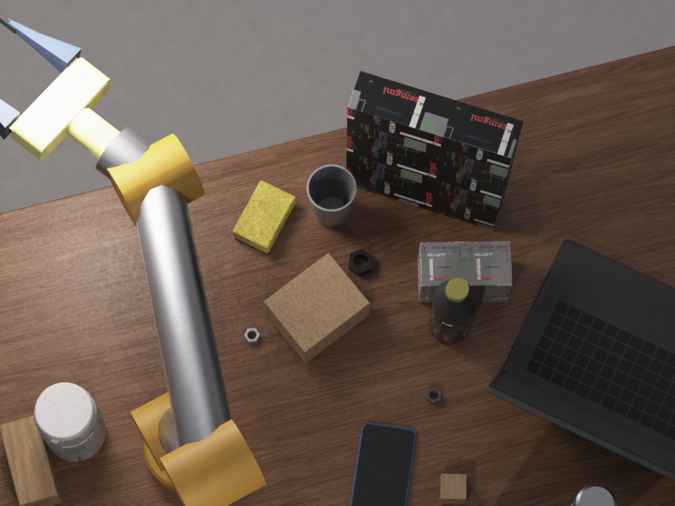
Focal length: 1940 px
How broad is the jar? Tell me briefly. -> Maybe 8 centimeters.
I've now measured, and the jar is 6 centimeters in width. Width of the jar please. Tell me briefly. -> 6 centimeters wide.
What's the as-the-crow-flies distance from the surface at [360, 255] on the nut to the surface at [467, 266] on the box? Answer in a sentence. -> It comes to 12 centimeters.
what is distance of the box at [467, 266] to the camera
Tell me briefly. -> 197 centimeters.
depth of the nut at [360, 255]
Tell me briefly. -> Depth: 203 centimeters.
